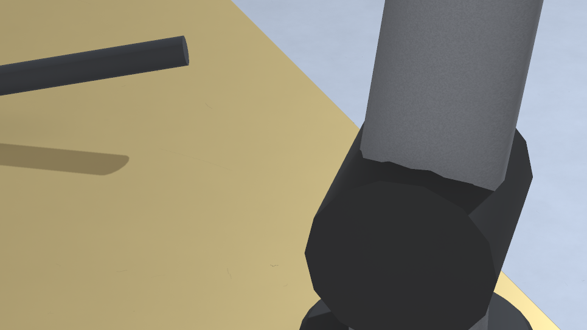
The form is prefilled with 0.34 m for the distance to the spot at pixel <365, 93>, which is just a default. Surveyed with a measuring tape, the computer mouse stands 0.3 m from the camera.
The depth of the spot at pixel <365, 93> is 3 m.
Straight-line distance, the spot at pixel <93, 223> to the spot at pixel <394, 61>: 0.36 m.
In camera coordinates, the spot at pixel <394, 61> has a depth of 1.03 m.
